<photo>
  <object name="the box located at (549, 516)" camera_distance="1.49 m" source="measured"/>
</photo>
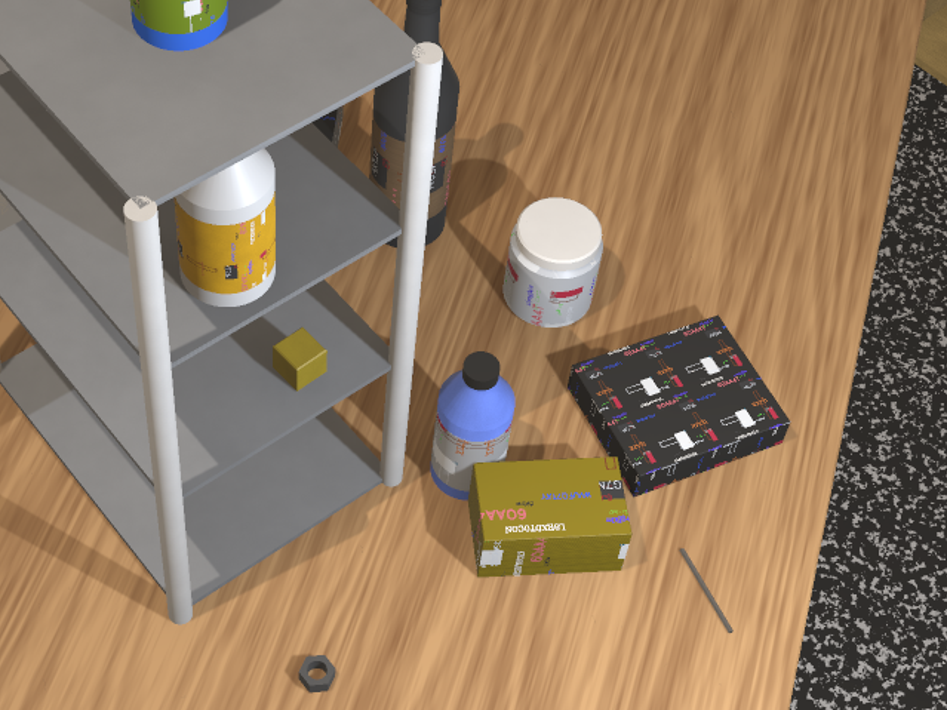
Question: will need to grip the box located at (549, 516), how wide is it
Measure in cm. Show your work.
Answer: Distance = 149.0 cm (given)
Edge pixels: (471, 520), (627, 513)
Apparent size = sqrt((627 - 471)^2 + (520 - 513)^2) = 156 px
Focal length: about 1800 px
True size = distance * apparent size / focal length = 149.0 * 156 / 1800 = 12.9 cm
